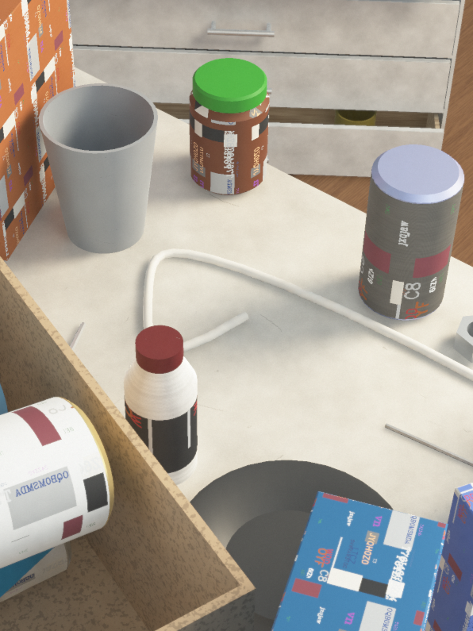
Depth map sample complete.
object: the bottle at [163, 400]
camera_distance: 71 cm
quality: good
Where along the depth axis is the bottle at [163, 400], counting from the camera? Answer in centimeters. 71 cm
